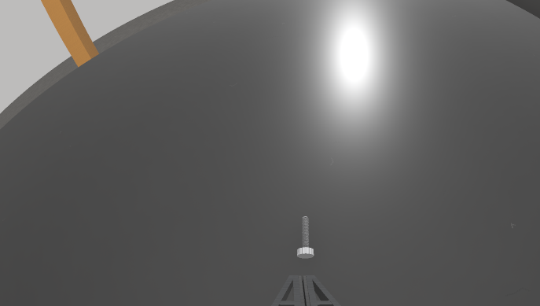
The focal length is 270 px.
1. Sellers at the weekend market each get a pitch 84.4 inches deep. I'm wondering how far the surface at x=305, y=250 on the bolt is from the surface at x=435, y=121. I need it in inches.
6 inches
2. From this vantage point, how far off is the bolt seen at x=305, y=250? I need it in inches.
5.6 inches
